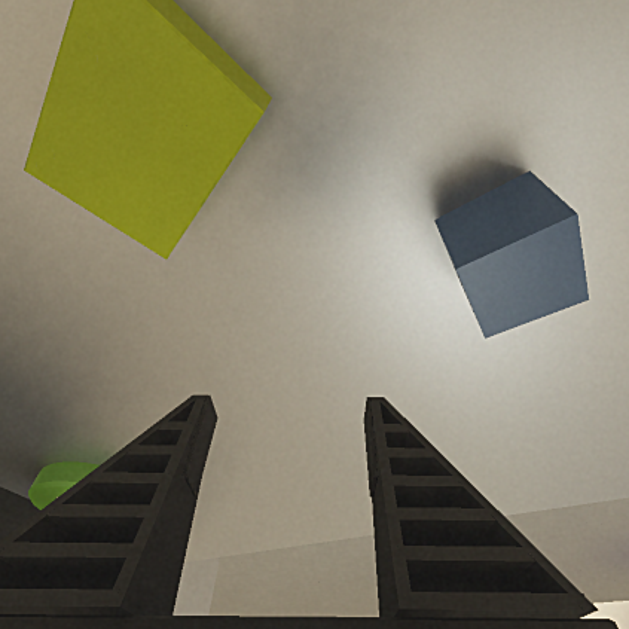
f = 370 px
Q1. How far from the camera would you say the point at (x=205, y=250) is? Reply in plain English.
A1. It's about 17.5cm away.

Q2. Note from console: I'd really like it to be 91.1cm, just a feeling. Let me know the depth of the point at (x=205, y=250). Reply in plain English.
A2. The camera is 17.5cm from the point at (x=205, y=250).

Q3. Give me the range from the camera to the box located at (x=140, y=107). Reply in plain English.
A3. 12cm.

